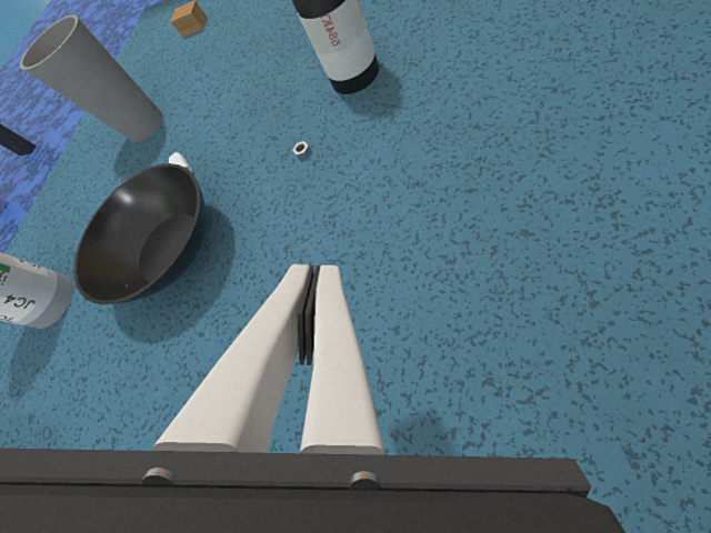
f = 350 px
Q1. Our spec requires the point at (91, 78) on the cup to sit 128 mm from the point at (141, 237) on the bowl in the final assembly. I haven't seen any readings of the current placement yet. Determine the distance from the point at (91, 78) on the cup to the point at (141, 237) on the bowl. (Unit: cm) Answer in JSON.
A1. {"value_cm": 16.5}

